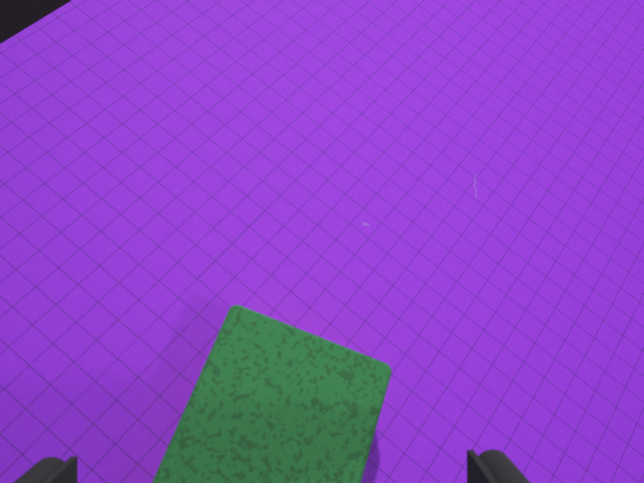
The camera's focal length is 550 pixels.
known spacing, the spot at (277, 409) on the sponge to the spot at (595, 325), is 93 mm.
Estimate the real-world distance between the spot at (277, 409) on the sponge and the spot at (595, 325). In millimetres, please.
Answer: 93 mm.
